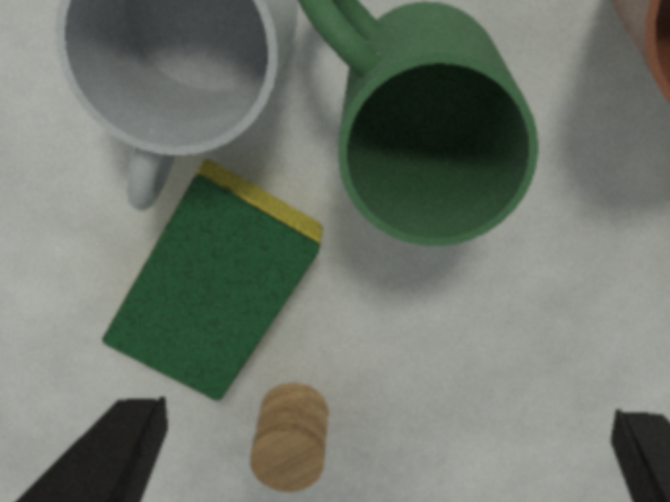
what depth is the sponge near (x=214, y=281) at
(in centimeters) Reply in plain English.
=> The range from the camera to the sponge near (x=214, y=281) is 39 centimeters.
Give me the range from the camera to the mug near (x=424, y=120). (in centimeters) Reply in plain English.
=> The z-distance from the camera to the mug near (x=424, y=120) is 38 centimeters.
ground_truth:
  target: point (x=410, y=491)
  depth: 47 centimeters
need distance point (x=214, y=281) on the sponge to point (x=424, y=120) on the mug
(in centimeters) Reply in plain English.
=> The direct distance between point (x=214, y=281) on the sponge and point (x=424, y=120) on the mug works out to 11 centimeters.
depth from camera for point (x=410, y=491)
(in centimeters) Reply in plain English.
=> Relative to the camera, point (x=410, y=491) sits at a depth of 47 centimeters.
